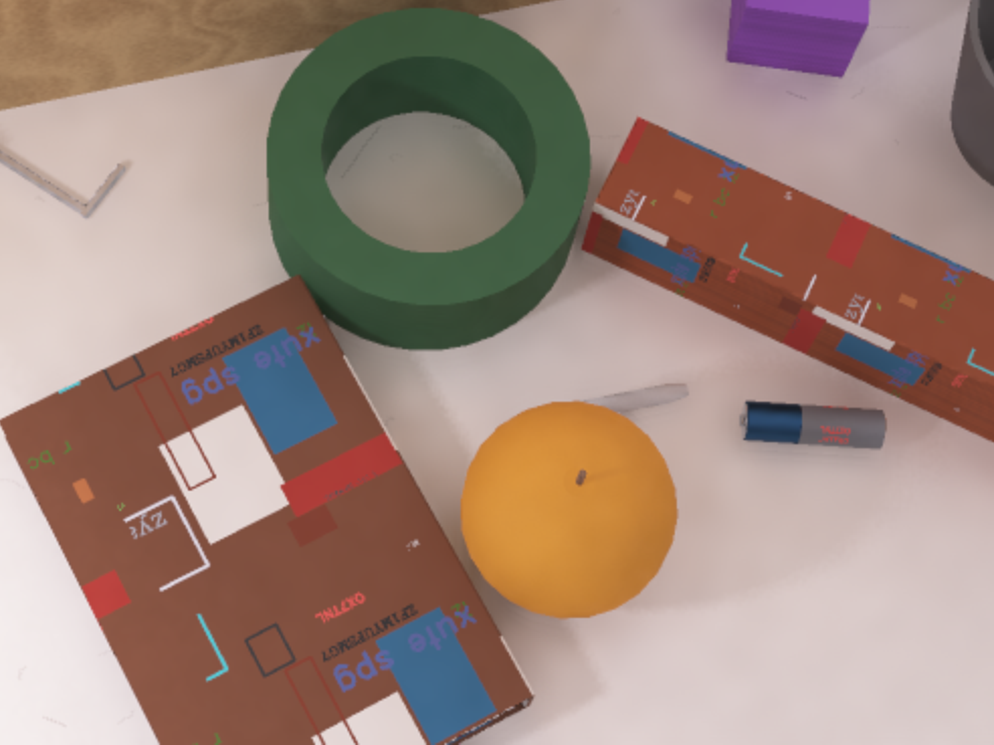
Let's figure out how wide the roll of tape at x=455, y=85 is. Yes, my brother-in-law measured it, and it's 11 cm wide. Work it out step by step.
Physical size ~ 11.0 cm (given)
Answer: 11.0 cm
